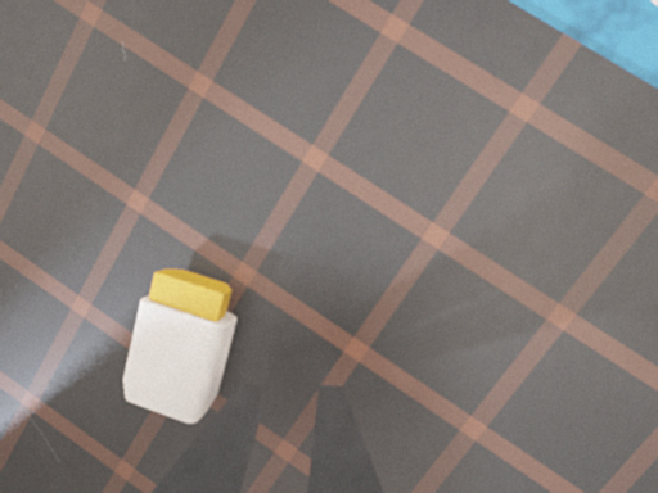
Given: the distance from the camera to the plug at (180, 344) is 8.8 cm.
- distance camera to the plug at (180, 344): 8.8 cm.
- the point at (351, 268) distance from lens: 9.1 cm.
